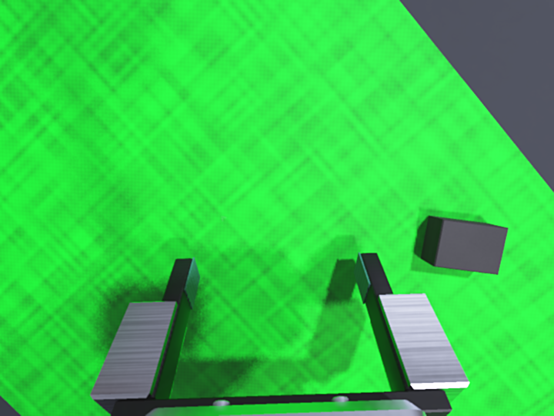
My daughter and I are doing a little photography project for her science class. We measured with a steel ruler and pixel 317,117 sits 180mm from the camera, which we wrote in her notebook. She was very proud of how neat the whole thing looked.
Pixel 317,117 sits 180mm from the camera.
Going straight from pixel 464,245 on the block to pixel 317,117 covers 117mm.
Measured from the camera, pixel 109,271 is 195mm away.
